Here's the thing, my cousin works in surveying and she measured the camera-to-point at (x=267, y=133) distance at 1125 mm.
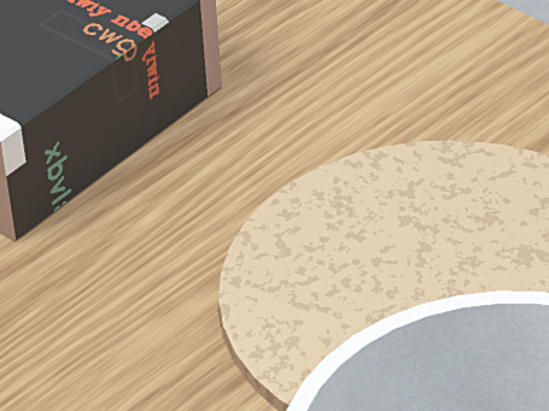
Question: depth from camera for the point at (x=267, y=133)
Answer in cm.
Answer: 112.5 cm

